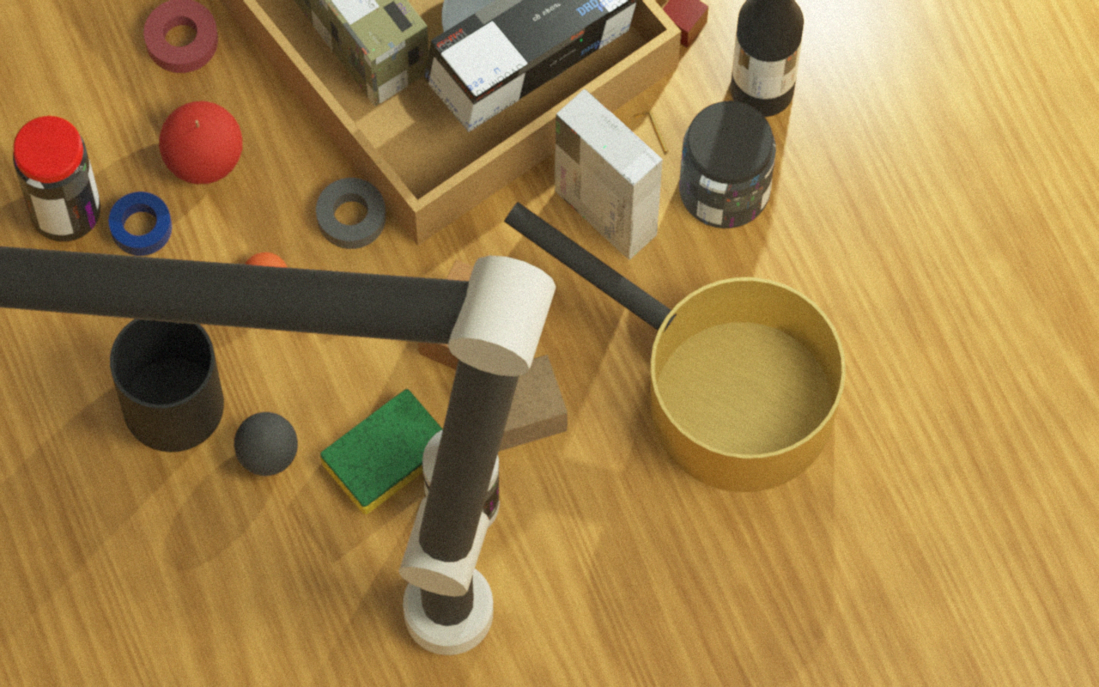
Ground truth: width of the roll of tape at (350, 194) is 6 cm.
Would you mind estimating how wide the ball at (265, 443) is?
5 cm.

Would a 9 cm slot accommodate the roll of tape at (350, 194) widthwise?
Yes.

